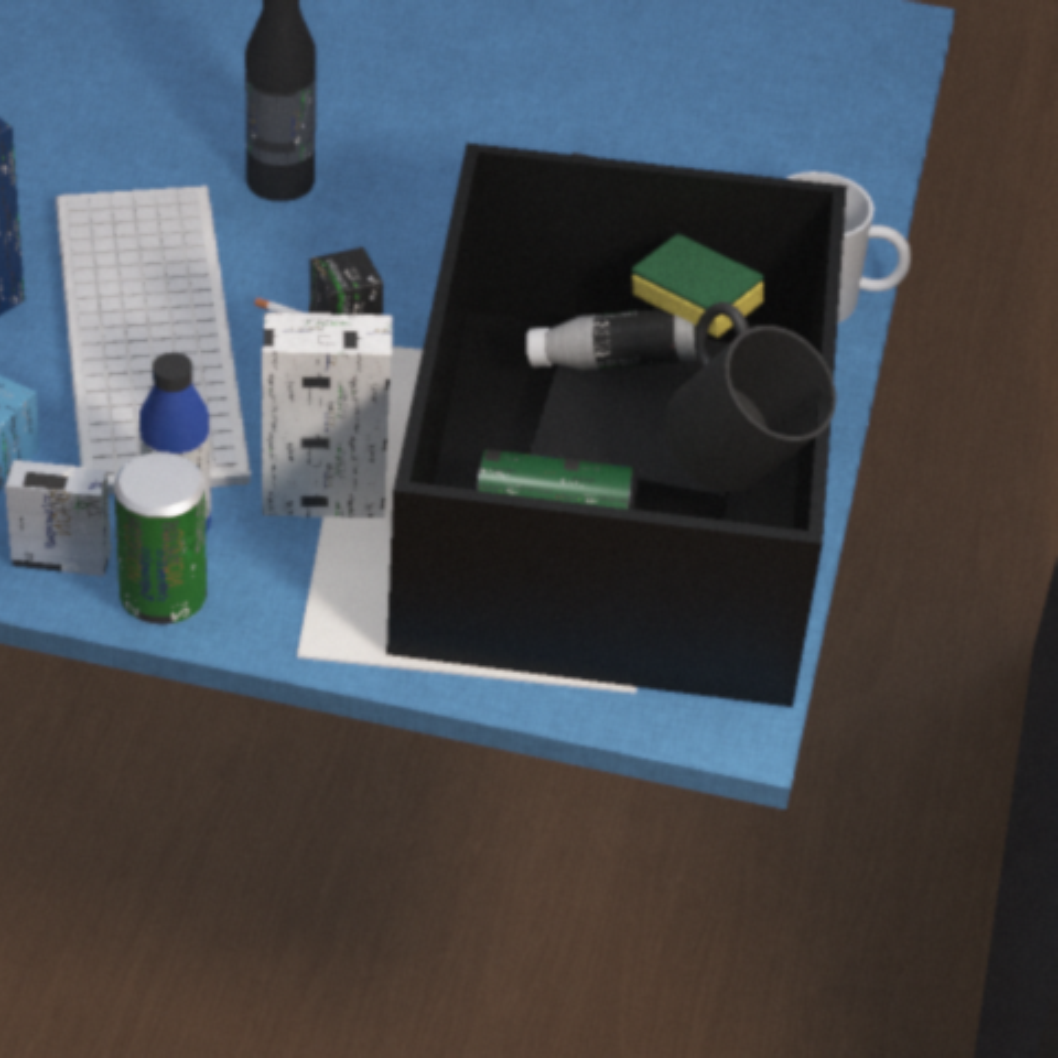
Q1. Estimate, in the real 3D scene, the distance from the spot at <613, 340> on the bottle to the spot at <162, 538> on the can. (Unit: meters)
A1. 0.42

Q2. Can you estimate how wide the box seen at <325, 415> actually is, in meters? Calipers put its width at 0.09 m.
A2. 0.09

